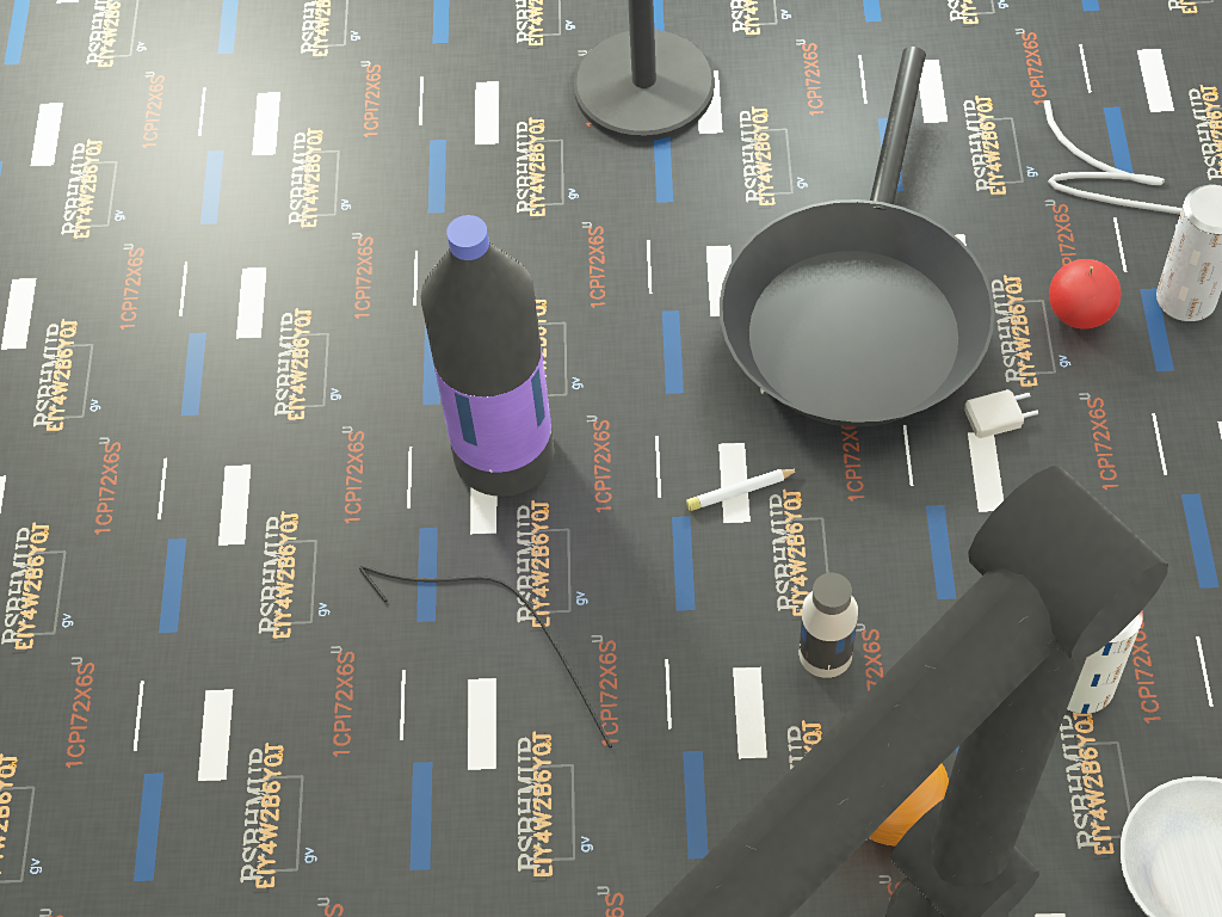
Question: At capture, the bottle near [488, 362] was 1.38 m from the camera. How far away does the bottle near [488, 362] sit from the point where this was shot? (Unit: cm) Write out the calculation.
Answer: Depth = 138.0 cm (as stated)
There's nothing to calculate: the depth is 138.0 cm.
